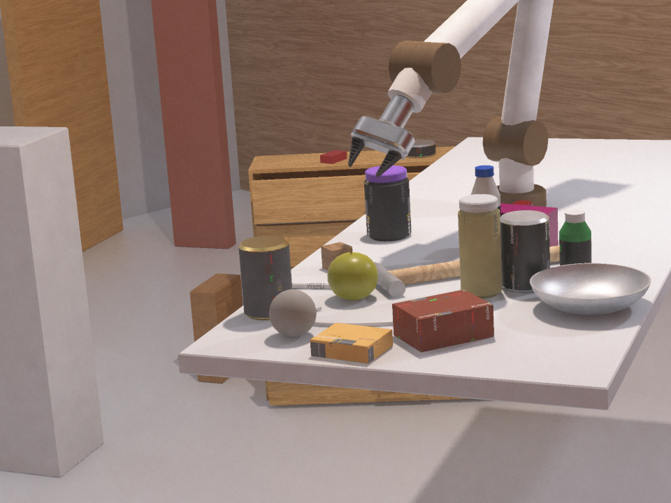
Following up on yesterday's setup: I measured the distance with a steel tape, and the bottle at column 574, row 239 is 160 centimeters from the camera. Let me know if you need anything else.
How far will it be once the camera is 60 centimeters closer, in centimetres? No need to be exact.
100 centimeters
